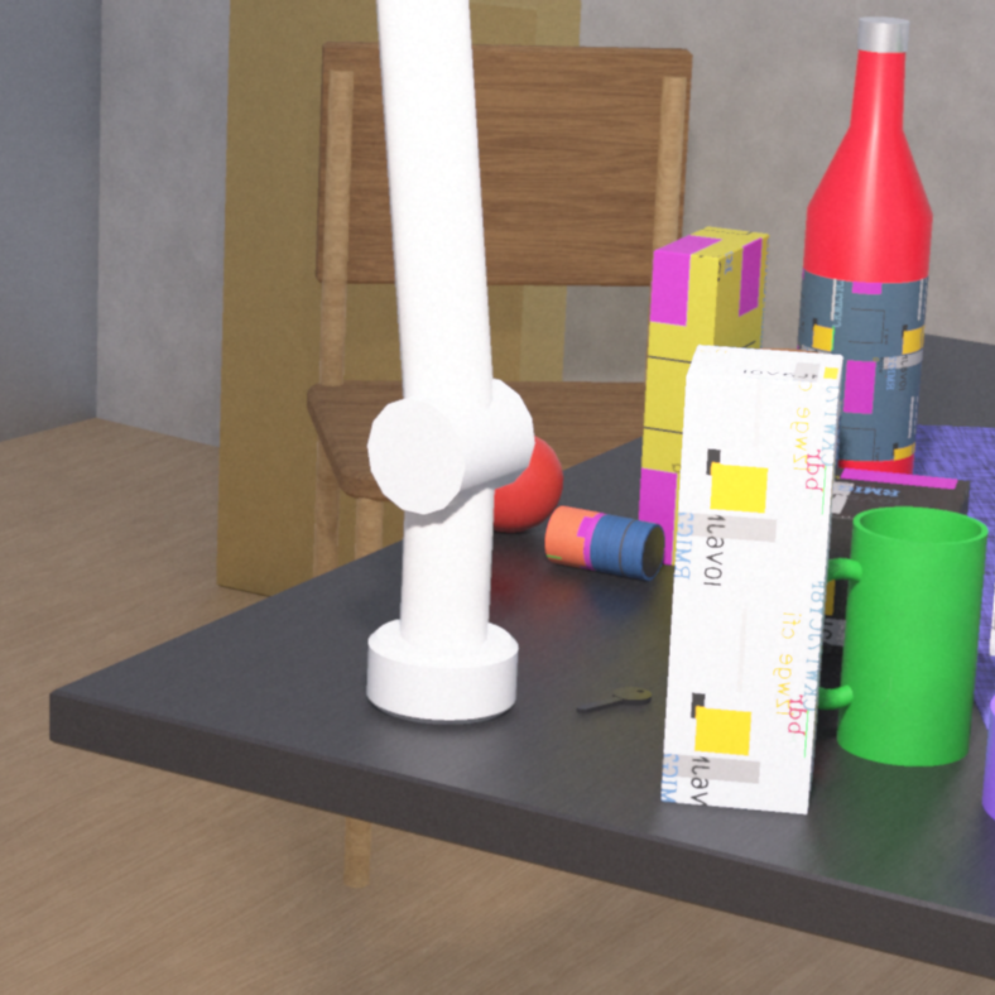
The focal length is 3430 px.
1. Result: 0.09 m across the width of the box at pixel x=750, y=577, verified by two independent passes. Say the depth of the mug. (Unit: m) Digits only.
2.17
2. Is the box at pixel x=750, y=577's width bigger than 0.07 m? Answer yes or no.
Yes.
